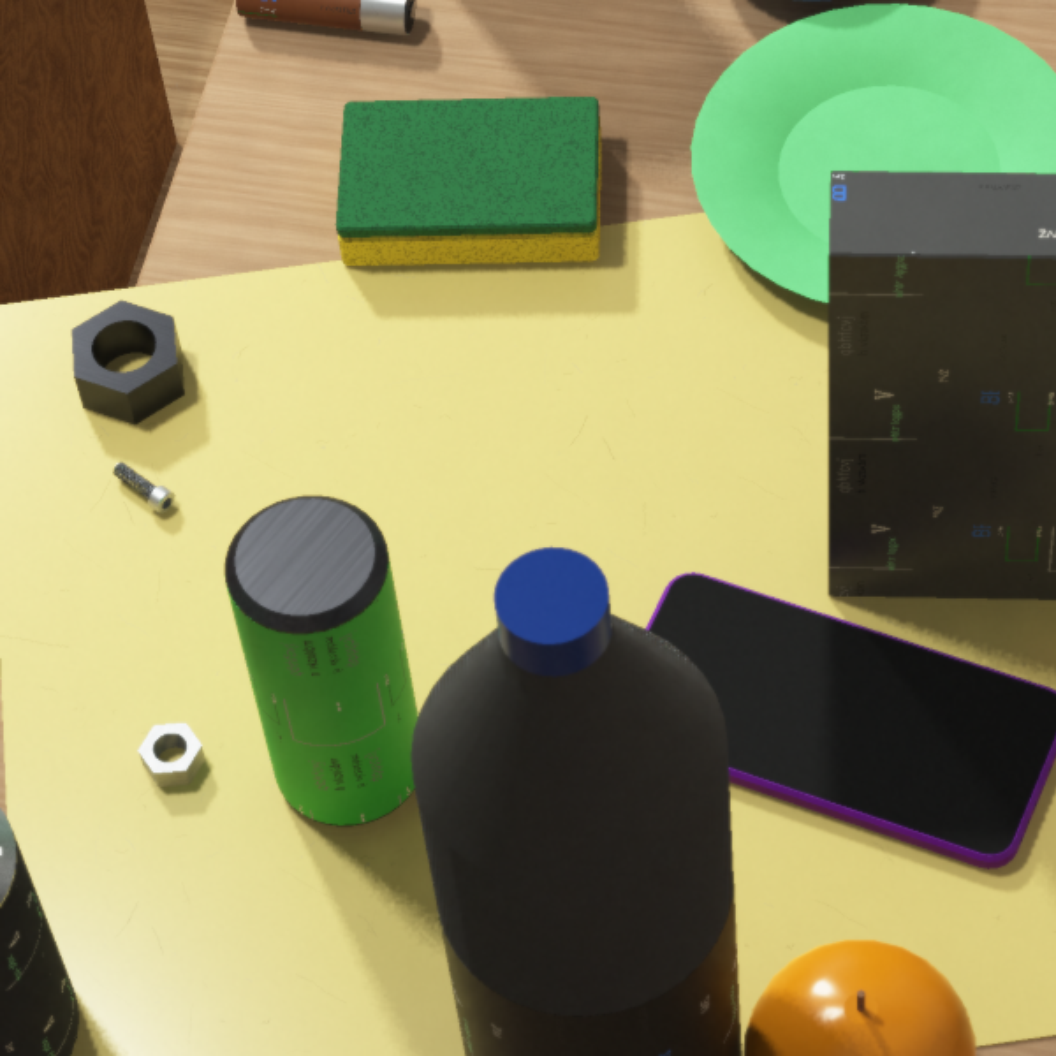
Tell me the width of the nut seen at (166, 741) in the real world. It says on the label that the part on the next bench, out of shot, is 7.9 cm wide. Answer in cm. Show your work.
Distance from the camera ≈ 125.7 cm
Opposite edges: (141, 758), (203, 751)
Span in pixels = sqrt((203 - 141)^2 + (758 - 751)^2) = 62 px
Focal length ≈ 3590 px
Physical span = distance from the camera * span in pixels / focal length = 125.7 * 62 / 3590 = 2.2 cm
